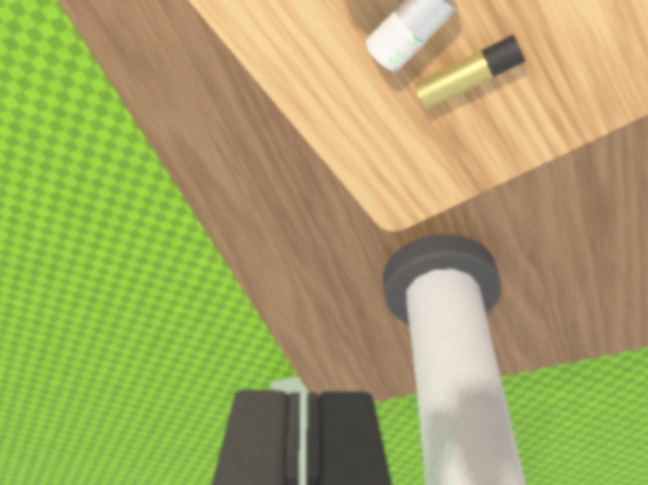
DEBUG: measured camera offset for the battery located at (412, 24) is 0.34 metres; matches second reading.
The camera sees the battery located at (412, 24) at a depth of 0.34 metres.
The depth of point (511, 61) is 0.36 metres.
